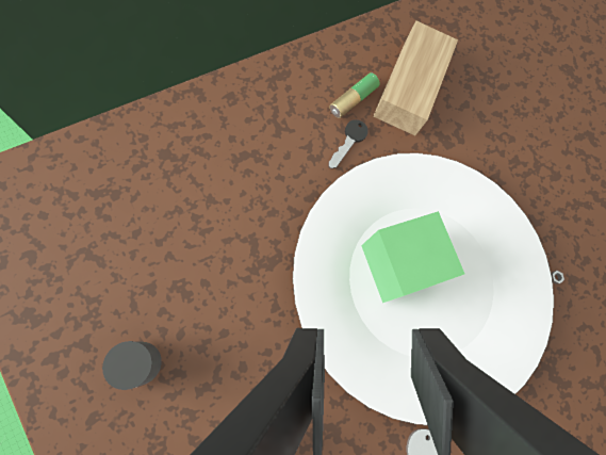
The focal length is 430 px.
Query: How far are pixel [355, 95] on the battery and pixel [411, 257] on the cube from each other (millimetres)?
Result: about 157 mm
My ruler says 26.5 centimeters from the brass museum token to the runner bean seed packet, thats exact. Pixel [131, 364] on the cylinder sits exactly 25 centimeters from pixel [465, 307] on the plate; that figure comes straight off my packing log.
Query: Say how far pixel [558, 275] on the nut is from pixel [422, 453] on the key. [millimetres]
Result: about 188 mm
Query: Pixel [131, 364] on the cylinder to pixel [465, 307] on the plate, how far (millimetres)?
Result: 250 mm
